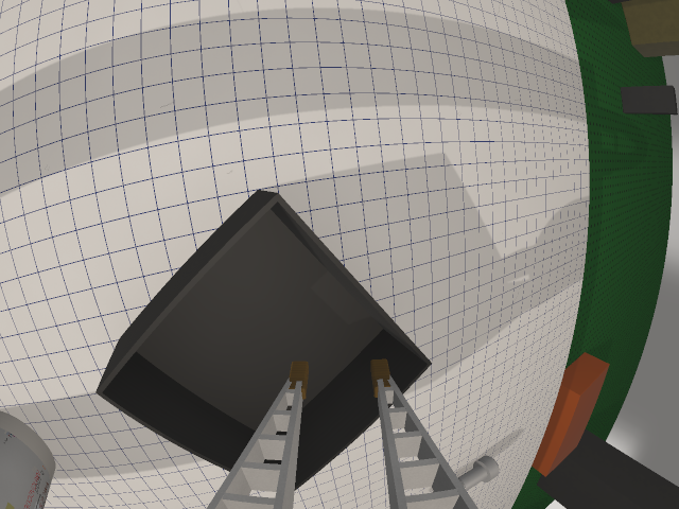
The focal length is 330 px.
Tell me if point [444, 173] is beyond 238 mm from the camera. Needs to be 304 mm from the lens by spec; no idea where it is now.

no

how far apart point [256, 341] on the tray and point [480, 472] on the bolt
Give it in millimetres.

roughly 298 mm

